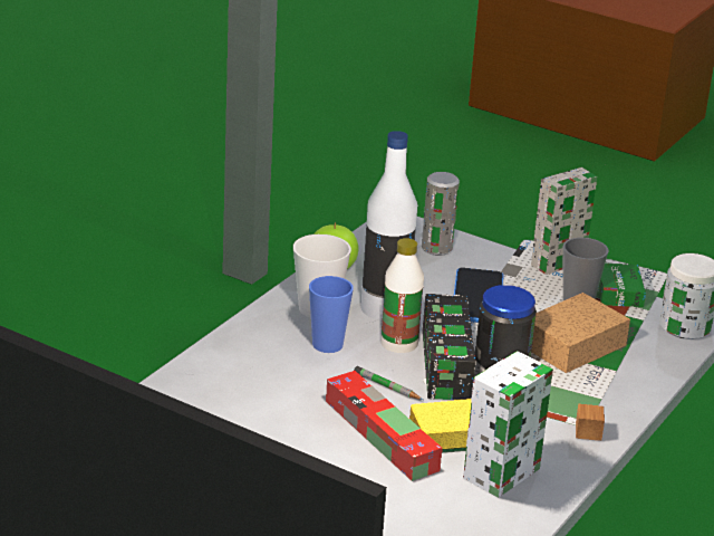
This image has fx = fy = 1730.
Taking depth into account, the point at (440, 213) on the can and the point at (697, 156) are 7.2 feet apart.
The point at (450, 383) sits 8.2 feet from the camera.
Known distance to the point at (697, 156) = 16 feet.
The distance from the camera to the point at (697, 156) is 16 feet.
